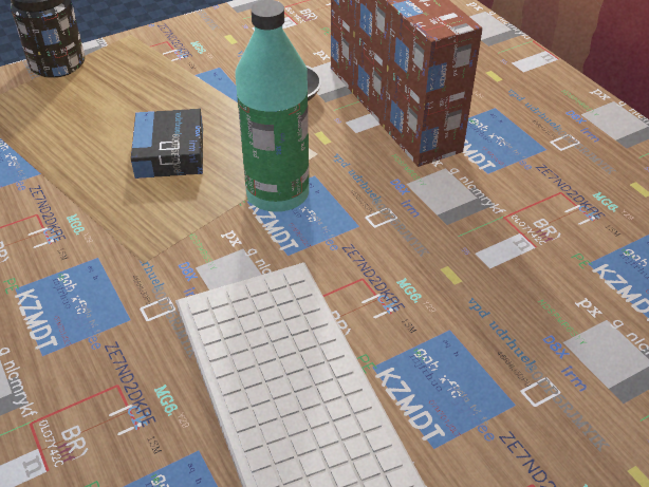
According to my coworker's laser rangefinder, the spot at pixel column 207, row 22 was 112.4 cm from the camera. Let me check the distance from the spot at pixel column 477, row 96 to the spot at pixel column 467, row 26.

~19.9 cm

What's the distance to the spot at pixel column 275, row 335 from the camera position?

~71.3 cm

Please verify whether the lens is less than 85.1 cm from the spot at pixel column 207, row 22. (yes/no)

no

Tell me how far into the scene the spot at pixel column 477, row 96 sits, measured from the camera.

~99.7 cm

